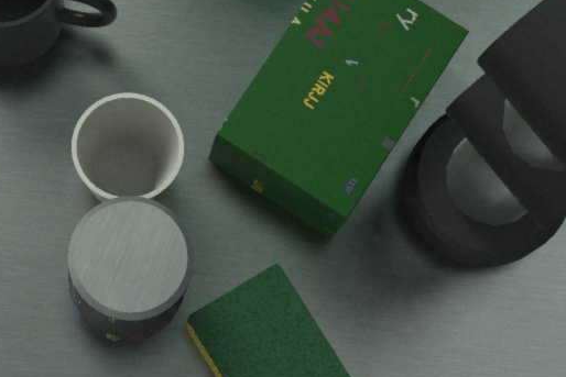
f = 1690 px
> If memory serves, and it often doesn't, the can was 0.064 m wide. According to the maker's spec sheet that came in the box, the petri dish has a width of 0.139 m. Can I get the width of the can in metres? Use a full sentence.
Measured across, the can comes to 0.072 m.
